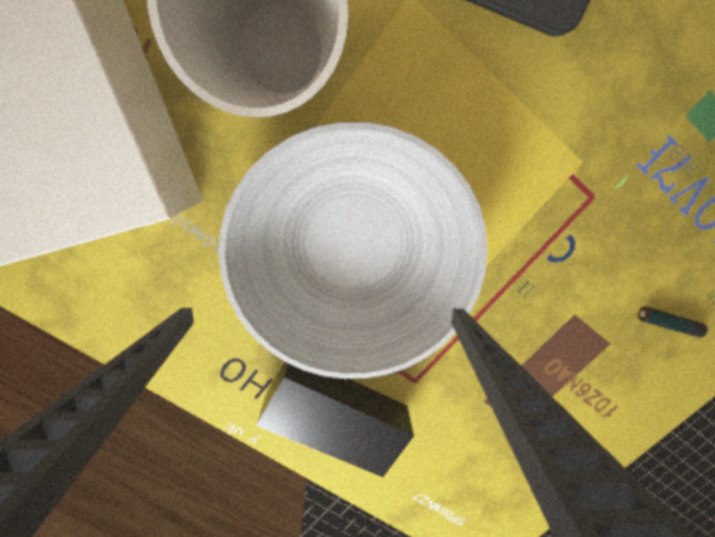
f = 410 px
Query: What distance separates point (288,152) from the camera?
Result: Maybe 20 cm.
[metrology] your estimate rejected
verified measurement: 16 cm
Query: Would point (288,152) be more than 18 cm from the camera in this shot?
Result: Nope
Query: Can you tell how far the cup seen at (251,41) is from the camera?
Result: Depth: 17 cm.
